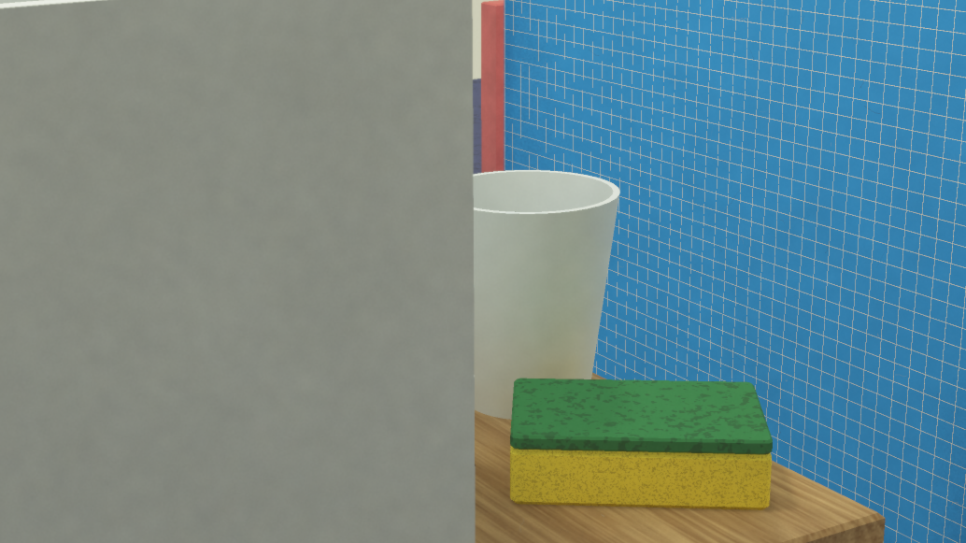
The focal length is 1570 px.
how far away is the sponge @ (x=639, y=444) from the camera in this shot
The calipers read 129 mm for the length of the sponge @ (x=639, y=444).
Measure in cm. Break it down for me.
Physical size: about 12.9 cm (given)
Edge pixels: (510, 439), (771, 446)
Size in pixels = sqrt((771 - 510)^2 + (446 - 439)^2) = 261 px
Depth = focal length * physical size / size in pixels = 1570 * 12.9 / 261 = 77.6 cm
